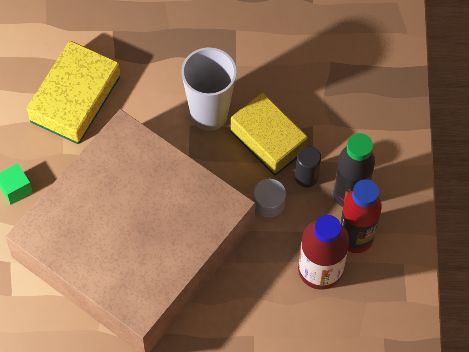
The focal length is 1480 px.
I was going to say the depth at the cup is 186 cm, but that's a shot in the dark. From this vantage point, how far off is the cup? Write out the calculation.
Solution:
Real span ≈ 6.2 cm
Edges: (186, 94), (234, 83)
Span in the image = sqrt((234 - 186)^2 + (94 - 83)^2) = 49 px
Distance from the camera = focal length * real span / span in the image = 1480 * 6.2 / 49 = 187.3 cm
